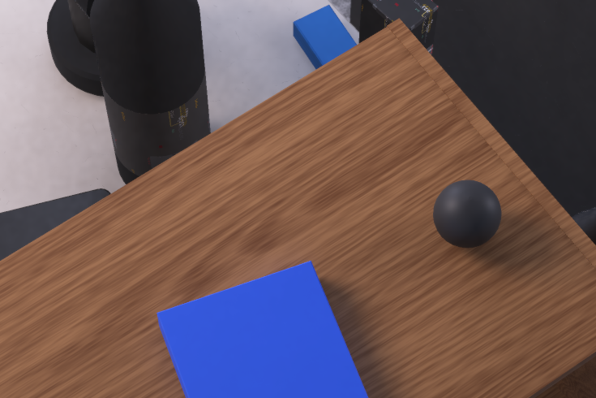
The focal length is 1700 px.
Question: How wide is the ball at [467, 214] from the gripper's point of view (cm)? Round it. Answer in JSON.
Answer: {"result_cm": 4}

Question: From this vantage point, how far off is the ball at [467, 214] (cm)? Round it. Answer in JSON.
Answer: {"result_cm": 105}

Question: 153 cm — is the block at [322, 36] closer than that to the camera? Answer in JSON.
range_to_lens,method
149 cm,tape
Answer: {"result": true}

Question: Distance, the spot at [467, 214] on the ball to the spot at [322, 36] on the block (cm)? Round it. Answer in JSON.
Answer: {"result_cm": 54}

